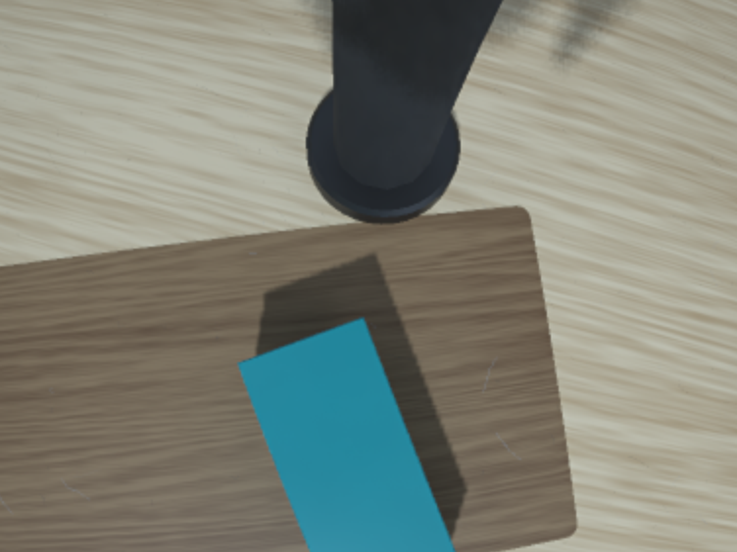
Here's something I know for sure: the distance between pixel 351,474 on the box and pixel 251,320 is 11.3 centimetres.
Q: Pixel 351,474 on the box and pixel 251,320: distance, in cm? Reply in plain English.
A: The segment joining pixel 351,474 on the box and pixel 251,320 has a length of 11.3 cm.
